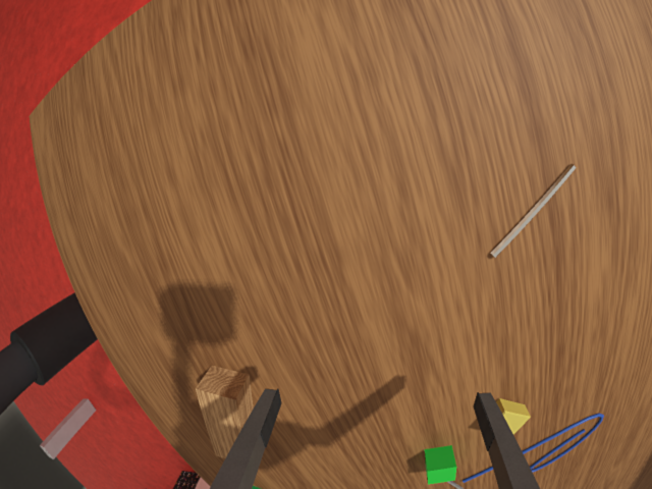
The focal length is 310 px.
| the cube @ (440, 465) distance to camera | 8 inches |
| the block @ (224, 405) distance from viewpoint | 8 inches |
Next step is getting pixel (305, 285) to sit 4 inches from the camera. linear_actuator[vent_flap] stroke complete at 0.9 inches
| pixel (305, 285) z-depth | 8 inches |
